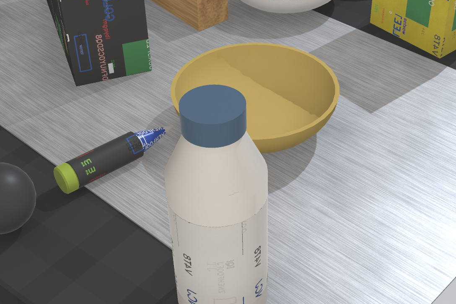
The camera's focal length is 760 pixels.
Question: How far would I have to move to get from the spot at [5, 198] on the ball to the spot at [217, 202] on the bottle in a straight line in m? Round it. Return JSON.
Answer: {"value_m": 0.15}

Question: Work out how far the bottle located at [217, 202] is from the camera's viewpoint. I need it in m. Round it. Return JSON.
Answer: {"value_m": 0.34}

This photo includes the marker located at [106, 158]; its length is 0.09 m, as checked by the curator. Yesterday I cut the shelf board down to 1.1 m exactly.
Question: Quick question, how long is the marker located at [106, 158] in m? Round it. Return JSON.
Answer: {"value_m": 0.09}

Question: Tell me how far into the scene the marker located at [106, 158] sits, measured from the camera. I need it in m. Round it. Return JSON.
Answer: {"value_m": 0.5}

